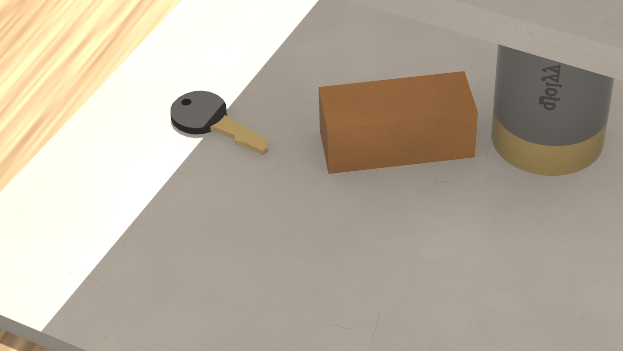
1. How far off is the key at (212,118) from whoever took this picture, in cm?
55.4 cm
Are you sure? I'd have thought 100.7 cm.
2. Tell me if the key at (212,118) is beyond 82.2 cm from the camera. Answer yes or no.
no
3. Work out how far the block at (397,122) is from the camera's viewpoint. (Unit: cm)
52.2 cm
